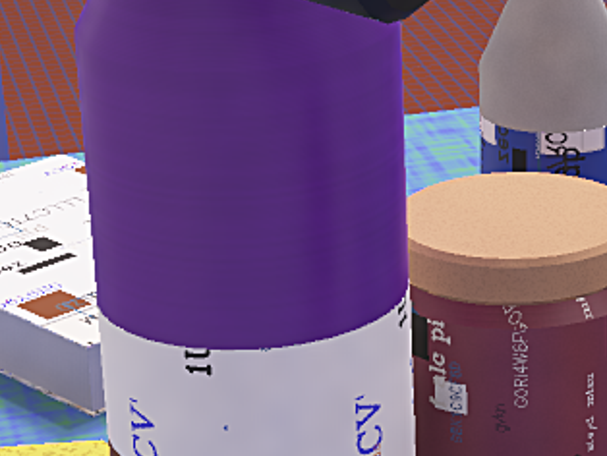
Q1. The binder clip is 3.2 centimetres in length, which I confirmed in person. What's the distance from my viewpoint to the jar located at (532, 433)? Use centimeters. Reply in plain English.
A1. The distance between the lens and the jar located at (532, 433) is 76 cm.

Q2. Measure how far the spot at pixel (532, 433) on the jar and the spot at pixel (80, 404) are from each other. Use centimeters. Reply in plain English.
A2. A straight line from the spot at pixel (532, 433) on the jar to the spot at pixel (80, 404) would be 30.5 cm long.

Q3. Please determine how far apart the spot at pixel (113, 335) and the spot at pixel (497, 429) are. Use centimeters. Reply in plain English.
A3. Taking depth into account, the spot at pixel (113, 335) and the spot at pixel (497, 429) are 12.6 cm apart.

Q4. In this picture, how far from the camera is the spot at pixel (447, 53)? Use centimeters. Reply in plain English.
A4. The depth of the spot at pixel (447, 53) is 414.8 cm.

